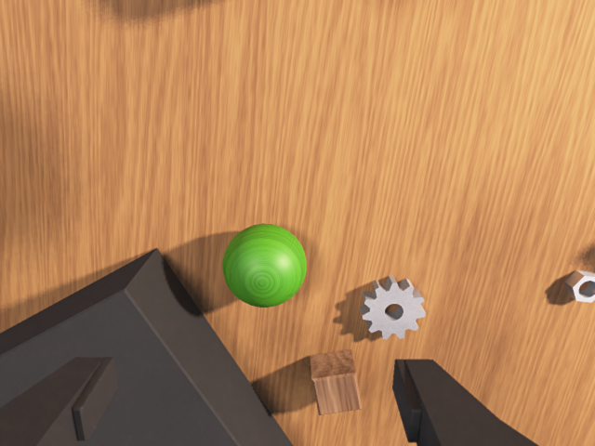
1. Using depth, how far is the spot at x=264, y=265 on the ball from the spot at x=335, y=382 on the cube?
About 2.8 inches
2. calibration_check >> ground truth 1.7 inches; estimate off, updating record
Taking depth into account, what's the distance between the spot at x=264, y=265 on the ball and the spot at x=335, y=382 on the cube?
1.7 inches
